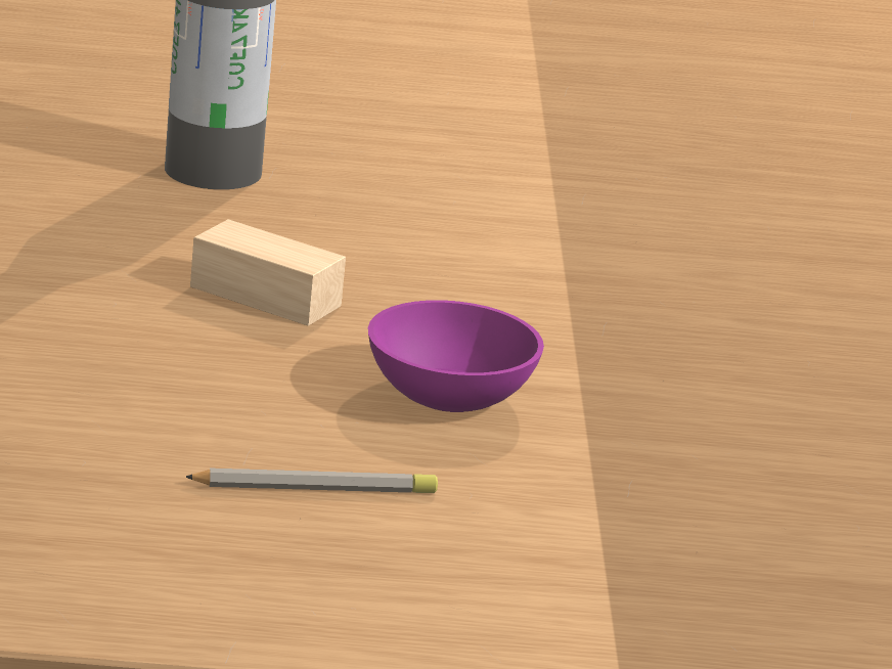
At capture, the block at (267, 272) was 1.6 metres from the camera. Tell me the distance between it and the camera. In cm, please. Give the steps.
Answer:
Depth = 160.0 cm (as stated)
No estimate is needed, so the answer is 160.0 cm.
